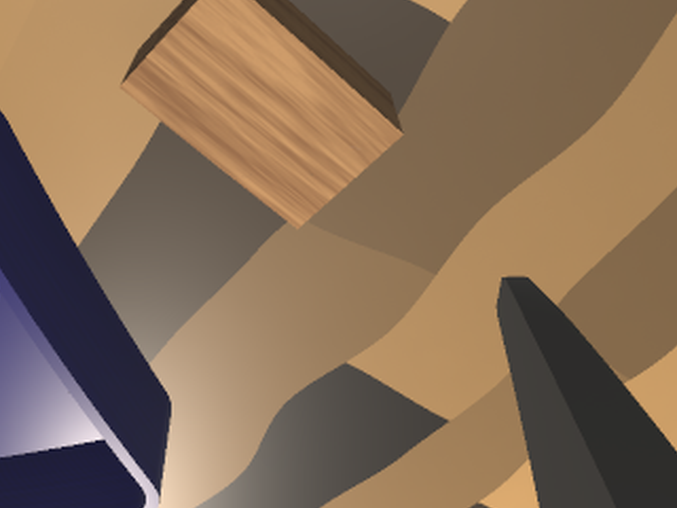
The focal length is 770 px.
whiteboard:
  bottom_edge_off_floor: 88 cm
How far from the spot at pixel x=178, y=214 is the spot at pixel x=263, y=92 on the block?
6.7 cm
